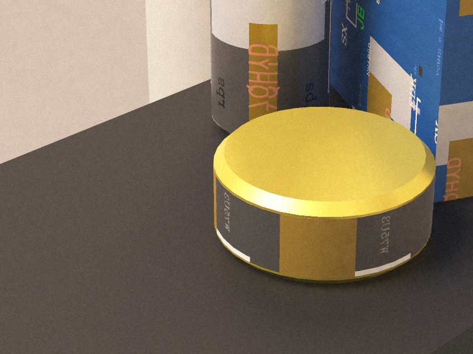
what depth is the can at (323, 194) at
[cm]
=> Roughly 51.1 cm.
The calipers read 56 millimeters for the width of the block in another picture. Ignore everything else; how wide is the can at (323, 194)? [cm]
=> Roughly 8.3 cm.
